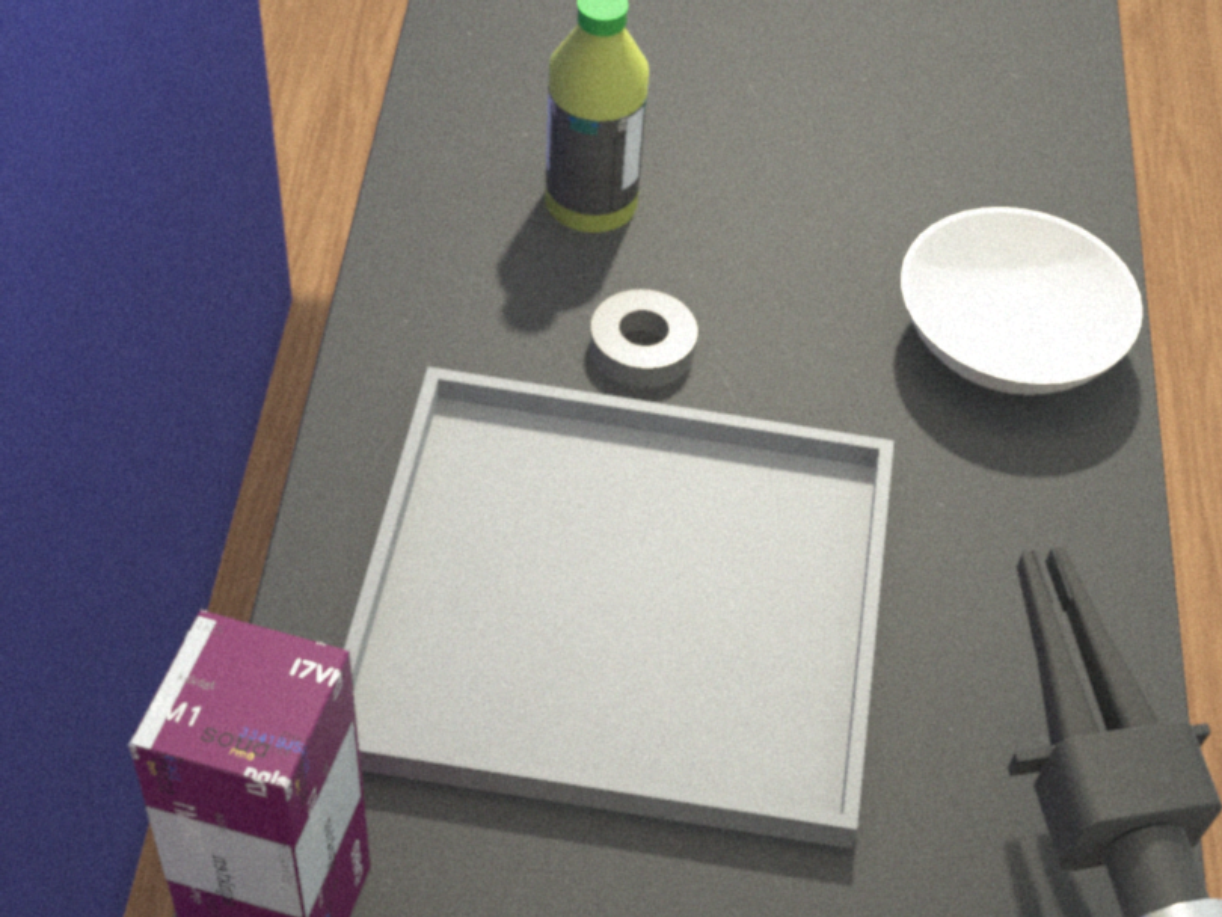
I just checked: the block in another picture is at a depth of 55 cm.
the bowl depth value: 128.3 cm.
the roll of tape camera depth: 119.9 cm.
